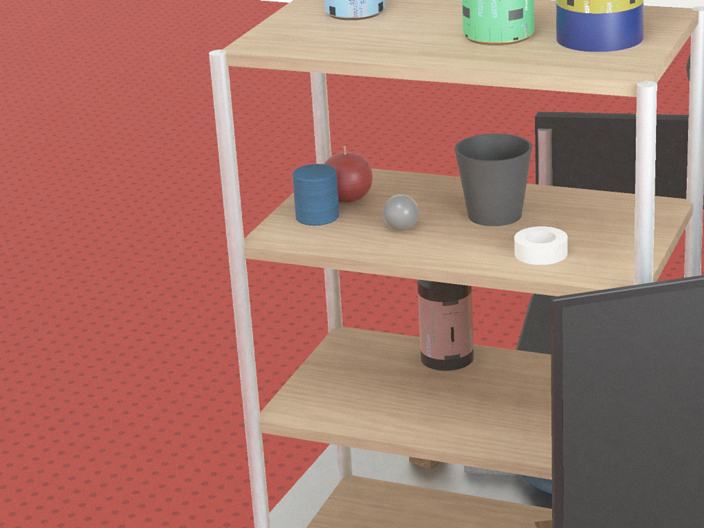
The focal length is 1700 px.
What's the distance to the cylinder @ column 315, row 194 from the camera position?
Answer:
about 6.2 ft
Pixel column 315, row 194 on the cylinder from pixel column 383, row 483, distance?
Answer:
about 1.7 ft
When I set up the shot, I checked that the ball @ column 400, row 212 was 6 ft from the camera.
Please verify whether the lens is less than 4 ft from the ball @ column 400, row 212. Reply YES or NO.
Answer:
NO
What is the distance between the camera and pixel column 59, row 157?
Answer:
about 18.6 ft
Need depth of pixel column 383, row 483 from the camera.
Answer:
about 7.2 ft
